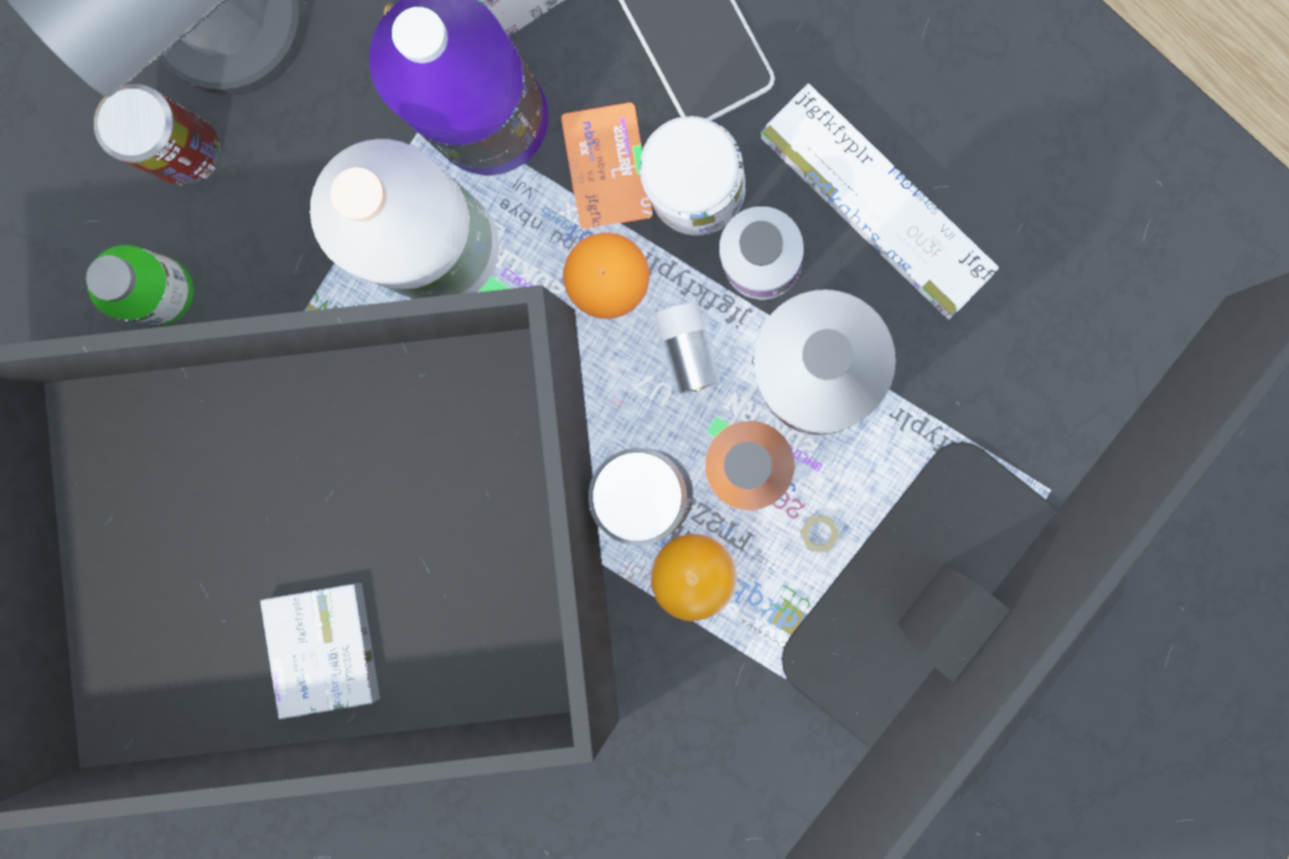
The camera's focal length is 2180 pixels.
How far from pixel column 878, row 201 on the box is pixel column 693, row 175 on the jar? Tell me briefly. 0.5 feet or so.
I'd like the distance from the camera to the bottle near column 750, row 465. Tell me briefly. Roughly 4.4 feet from the viewpoint.
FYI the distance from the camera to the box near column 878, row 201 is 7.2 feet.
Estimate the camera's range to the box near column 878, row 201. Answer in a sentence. That's 7.2 feet.
